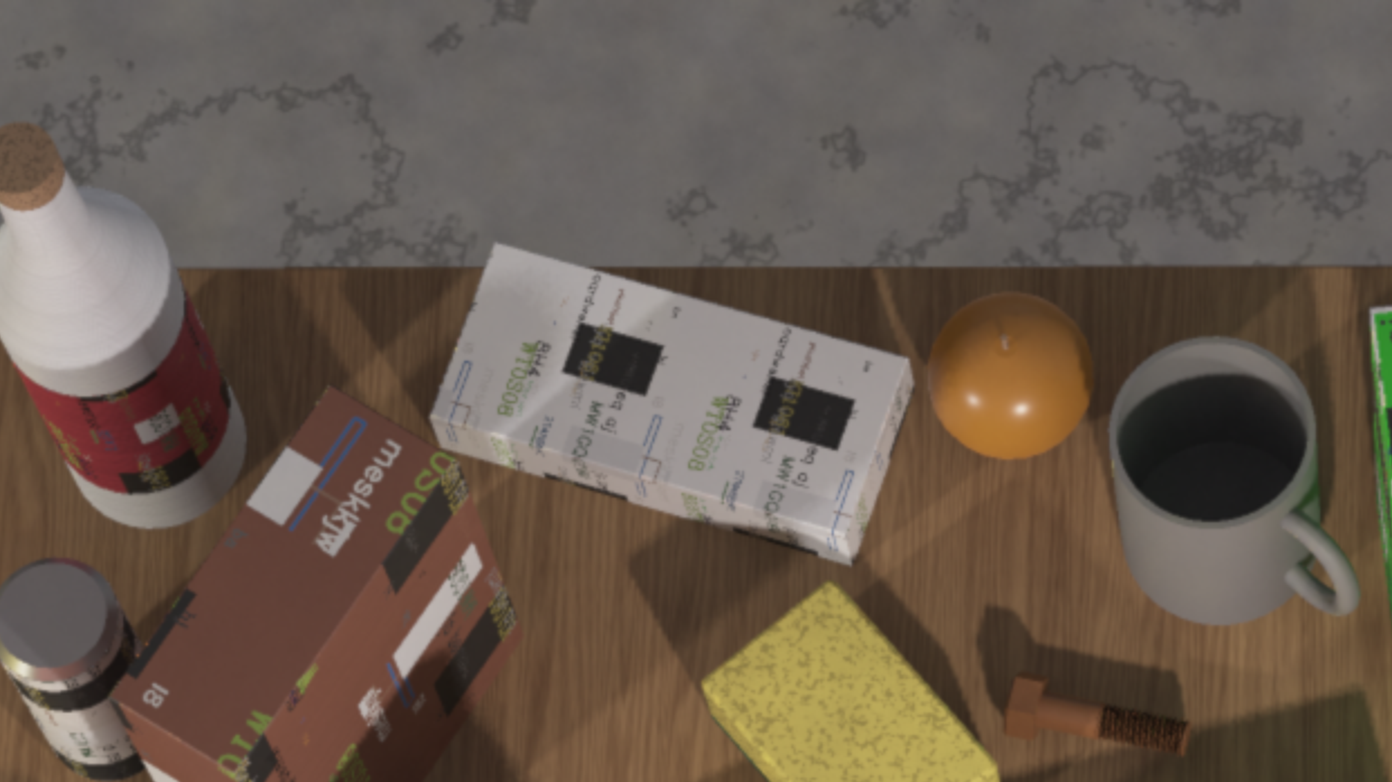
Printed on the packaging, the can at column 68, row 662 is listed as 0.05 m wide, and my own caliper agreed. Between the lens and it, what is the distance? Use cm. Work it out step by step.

True span = 5.0 cm (as stated)
Opposite edges: (25, 700), (137, 638)
Apparent span = sqrt((137 - 25)**2 + (700 - 638)**2) = 128 px
Focal length ~ 6900 px
Distance from the camera = focal length * true span / apparent span = 6900 * 5.0 / 128 = 269.5 cm
